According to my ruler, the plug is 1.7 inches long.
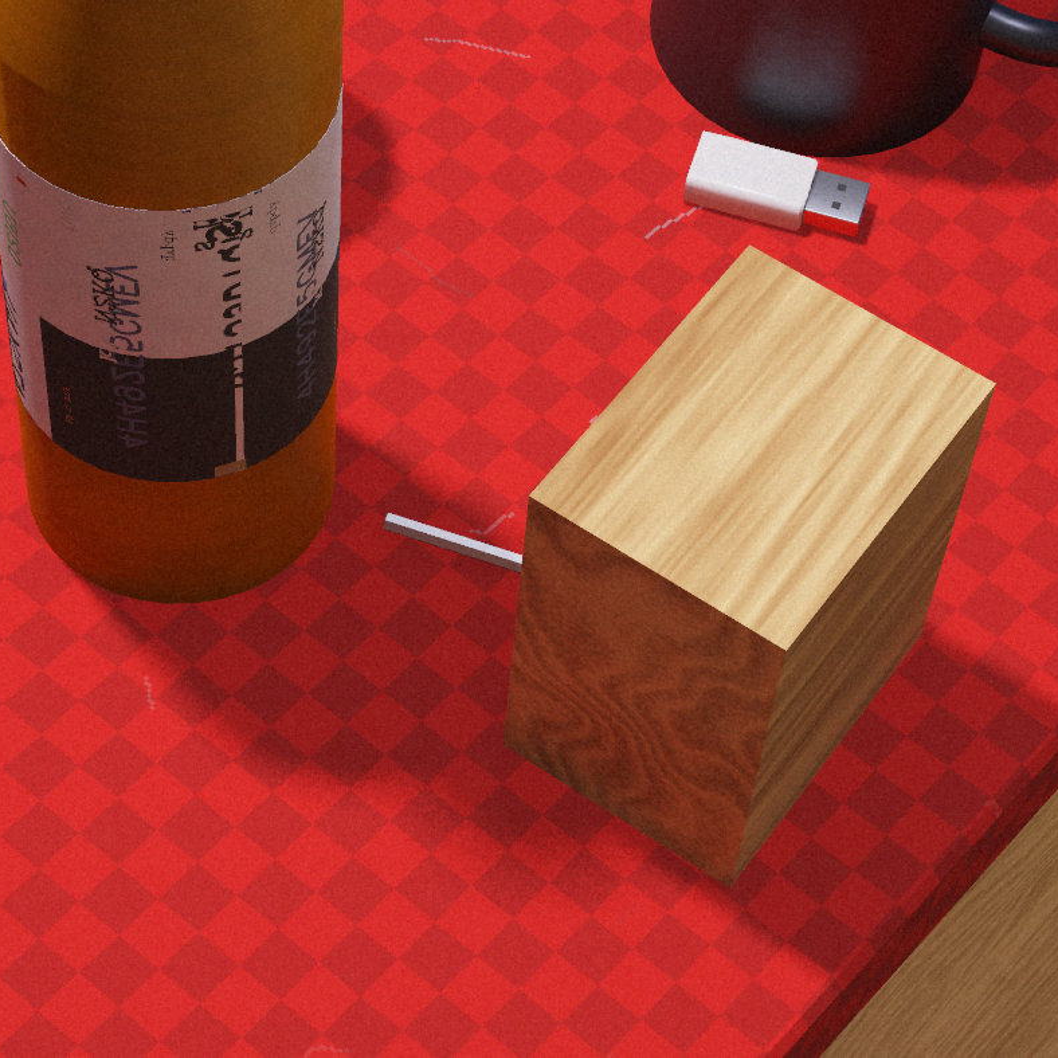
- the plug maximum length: 1.7 inches
